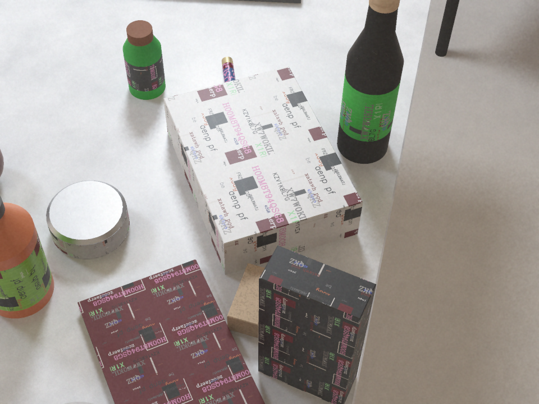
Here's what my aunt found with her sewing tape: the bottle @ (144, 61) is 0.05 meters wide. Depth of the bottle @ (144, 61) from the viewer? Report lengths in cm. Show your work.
True span: about 5.0 cm (your figure)
Endpoints: (125, 62), (162, 57)
Span in the image = sqrt((162 - 125)^2 + (62 - 57)^2) = 37 px
Focal length: about 880 px
Depth = focal length * true span / span in the image = 880 * 5.0 / 37 = 118.9 cm
